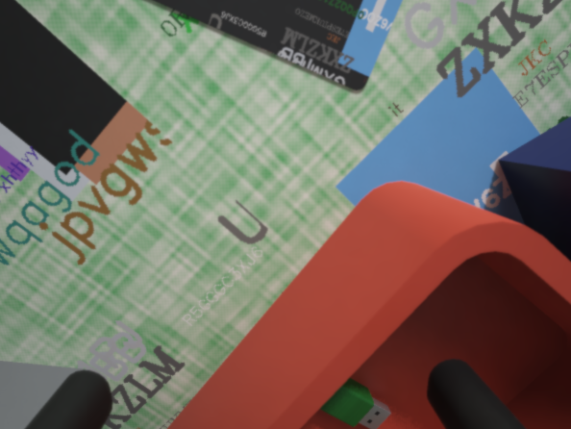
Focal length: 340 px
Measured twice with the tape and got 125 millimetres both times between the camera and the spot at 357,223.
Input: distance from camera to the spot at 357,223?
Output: 125 millimetres
